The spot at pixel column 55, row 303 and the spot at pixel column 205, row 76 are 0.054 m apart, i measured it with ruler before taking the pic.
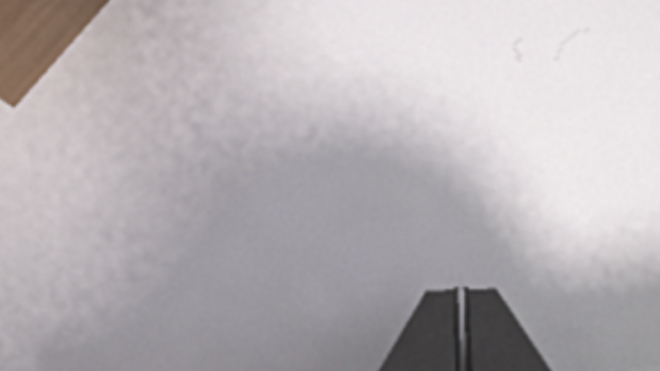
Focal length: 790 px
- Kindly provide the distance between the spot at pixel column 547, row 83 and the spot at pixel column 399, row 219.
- I get 0.046 m.
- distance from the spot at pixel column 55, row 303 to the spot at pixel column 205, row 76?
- Based on your figure, 0.054 m.
